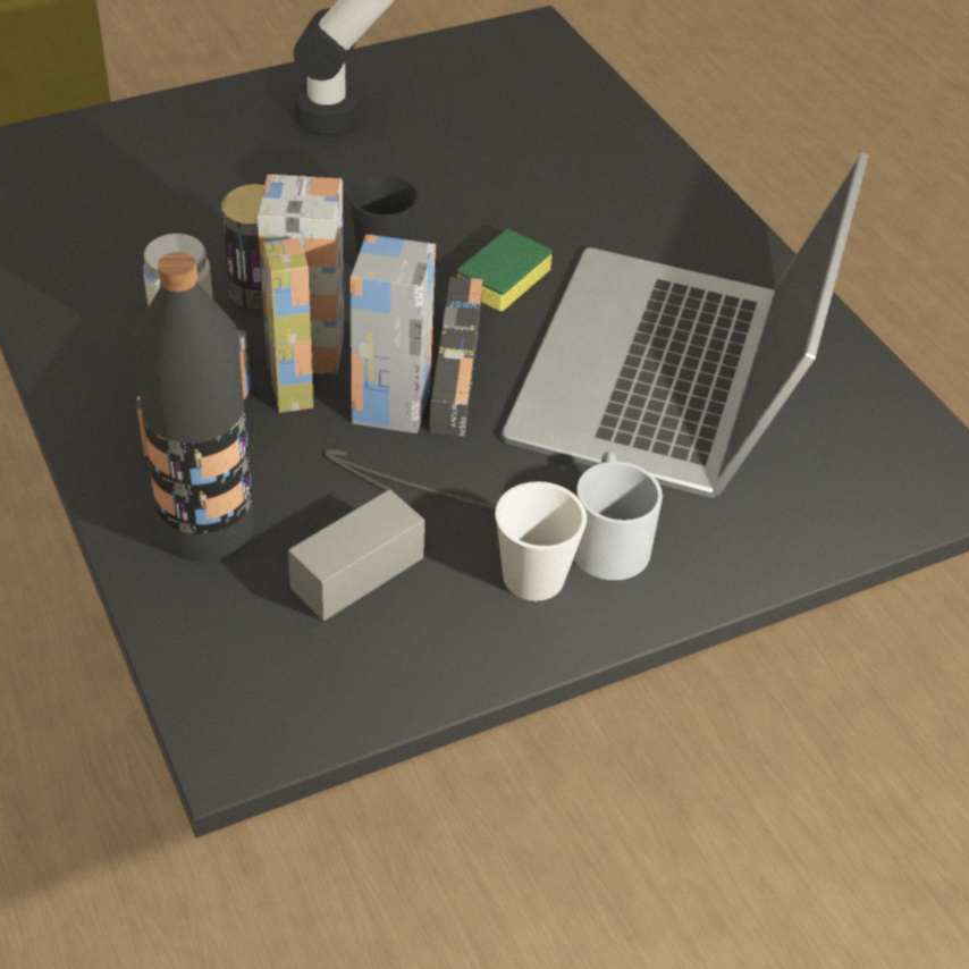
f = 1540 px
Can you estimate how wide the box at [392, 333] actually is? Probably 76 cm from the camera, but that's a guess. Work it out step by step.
Depth ≈ 144.8 cm
Opposite edges: (352, 332), (431, 335)
Span in the image = sqrt((431 - 352)^2 + (335 - 332)^2) = 79 px
Real span = depth * span in the image / focal length = 144.8 * 79 / 1540 = 7.4 cm
